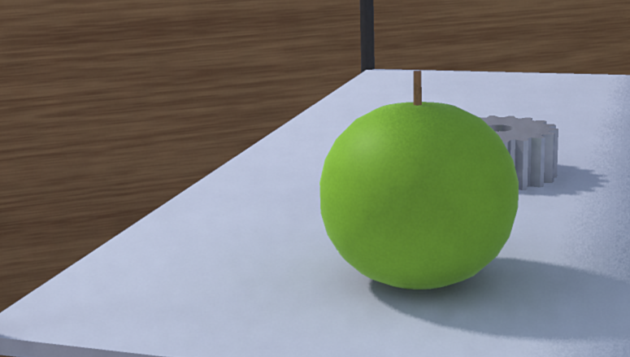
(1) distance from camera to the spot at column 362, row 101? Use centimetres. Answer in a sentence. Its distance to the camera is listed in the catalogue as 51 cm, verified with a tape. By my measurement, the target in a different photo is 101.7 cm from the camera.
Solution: The range from the camera to the spot at column 362, row 101 is 51cm.
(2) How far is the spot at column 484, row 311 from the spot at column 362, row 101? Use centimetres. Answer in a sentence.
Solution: Going straight from the spot at column 484, row 311 to the spot at column 362, row 101 covers 25.8cm.
